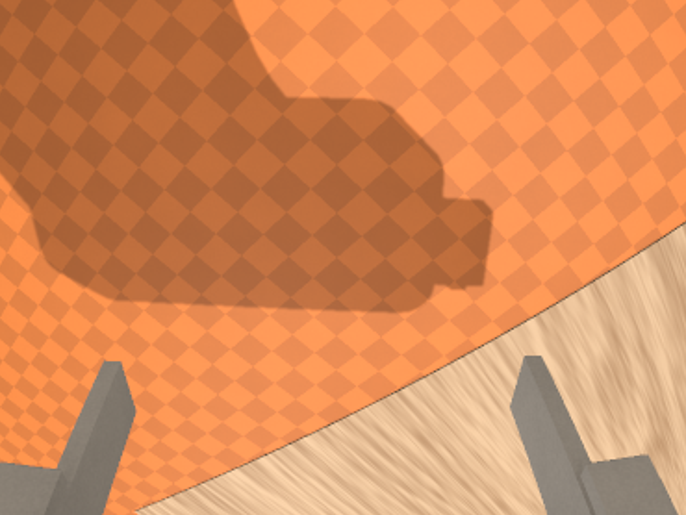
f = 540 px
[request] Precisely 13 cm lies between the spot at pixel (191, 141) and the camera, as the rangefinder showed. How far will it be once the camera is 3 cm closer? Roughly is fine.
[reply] That comes to 10 cm.
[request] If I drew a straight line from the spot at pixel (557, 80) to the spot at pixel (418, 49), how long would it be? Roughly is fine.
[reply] Straight line: 3 cm.
